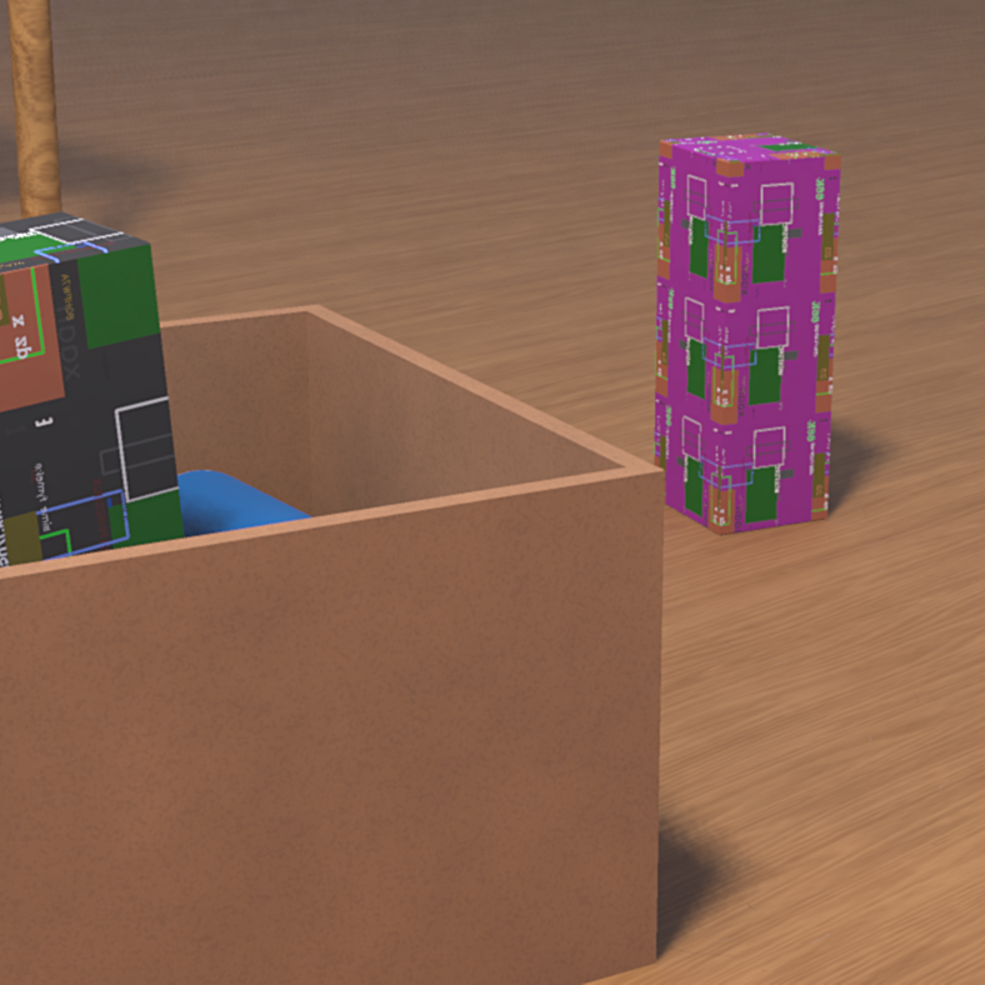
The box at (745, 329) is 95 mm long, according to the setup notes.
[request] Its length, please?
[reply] 95 mm
